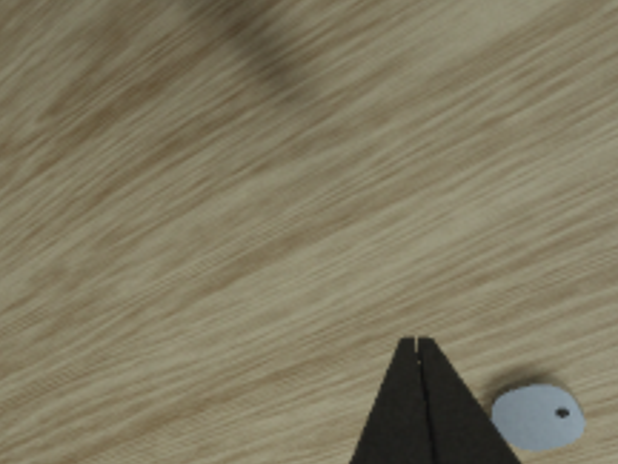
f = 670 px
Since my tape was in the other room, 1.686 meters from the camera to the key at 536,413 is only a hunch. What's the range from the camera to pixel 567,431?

Looks like 0.196 meters.

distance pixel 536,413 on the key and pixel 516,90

I get 0.099 meters.

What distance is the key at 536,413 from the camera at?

That's 0.196 meters.

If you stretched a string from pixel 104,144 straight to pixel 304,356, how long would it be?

That's roughly 0.088 meters.

